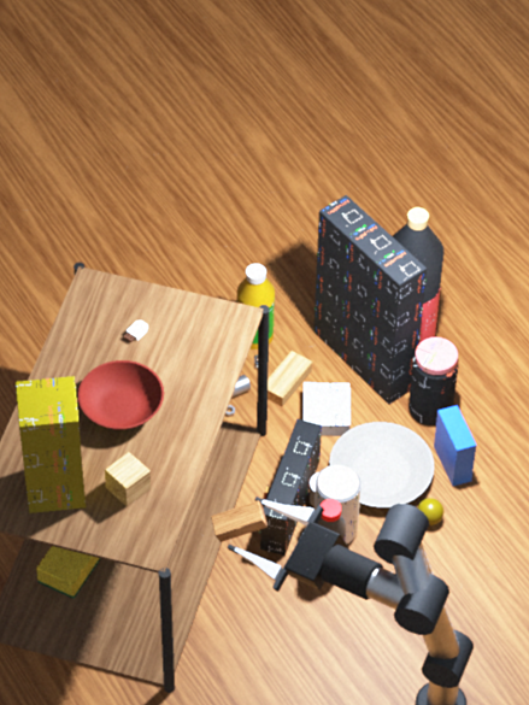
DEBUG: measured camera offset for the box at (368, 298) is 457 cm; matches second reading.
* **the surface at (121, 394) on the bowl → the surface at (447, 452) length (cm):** 73
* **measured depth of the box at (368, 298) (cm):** 457
